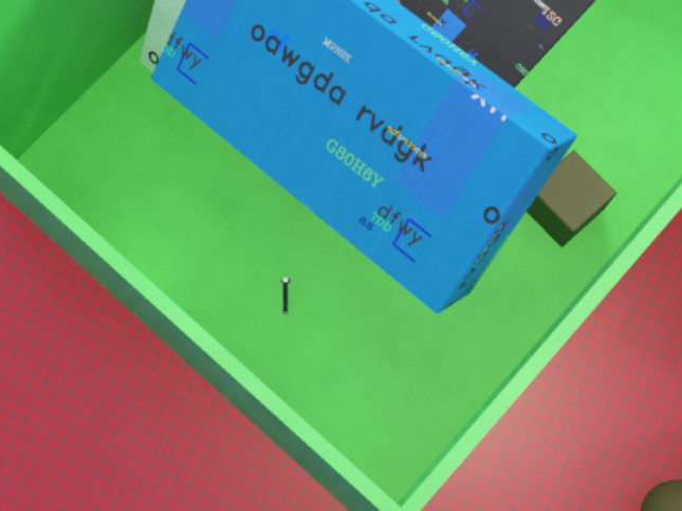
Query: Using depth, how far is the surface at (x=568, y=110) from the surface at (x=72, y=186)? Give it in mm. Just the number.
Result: 287
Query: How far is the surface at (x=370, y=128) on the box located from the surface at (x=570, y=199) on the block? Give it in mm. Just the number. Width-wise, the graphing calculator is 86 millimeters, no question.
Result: 173
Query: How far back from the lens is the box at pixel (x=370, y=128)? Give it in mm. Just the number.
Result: 526
